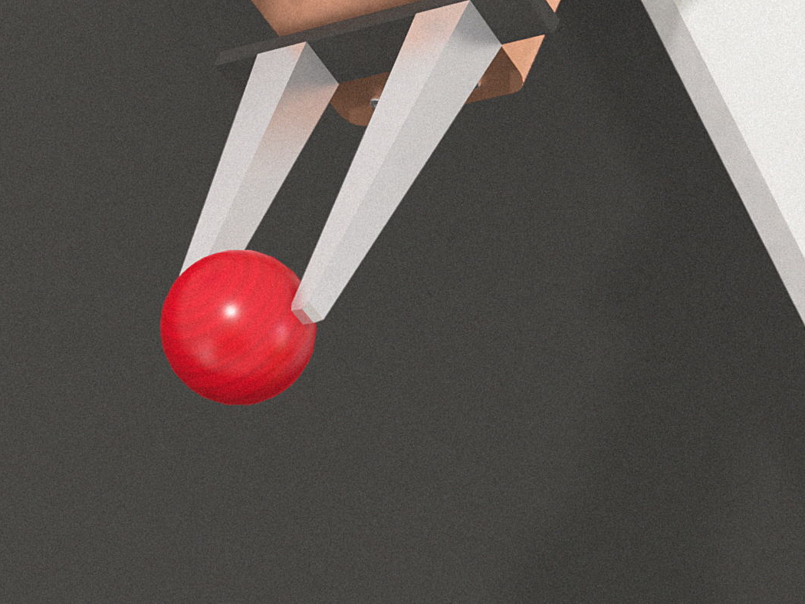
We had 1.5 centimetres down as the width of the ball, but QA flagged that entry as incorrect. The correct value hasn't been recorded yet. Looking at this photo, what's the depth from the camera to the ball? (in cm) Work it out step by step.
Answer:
True size ≈ 3.4 cm
Edge pixels: (164, 353), (290, 308)
Size in pixels = √((290 − 164)² + (353 − 308)²) = 134 px
Focal length ≈ 2490 px
Depth = focal length × true size ÷ size in pixels = 2490 × 3.4 ÷ 134 = 63.2 cm
